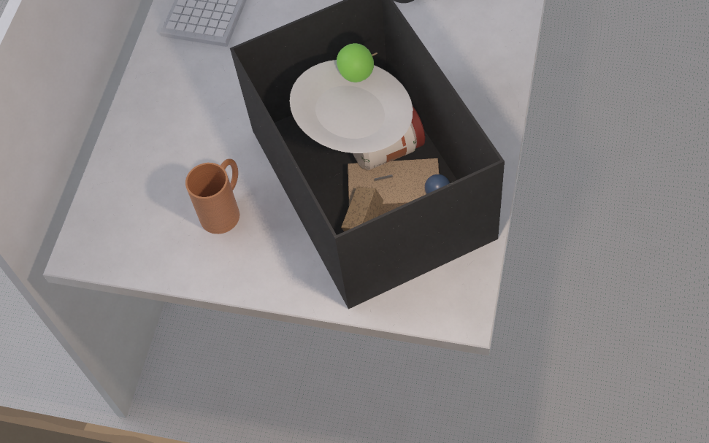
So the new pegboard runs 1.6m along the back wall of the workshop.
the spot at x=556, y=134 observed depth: 2.5m
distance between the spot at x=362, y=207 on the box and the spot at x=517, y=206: 0.9m
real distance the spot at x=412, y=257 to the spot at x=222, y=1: 0.7m
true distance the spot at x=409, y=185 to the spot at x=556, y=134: 1m
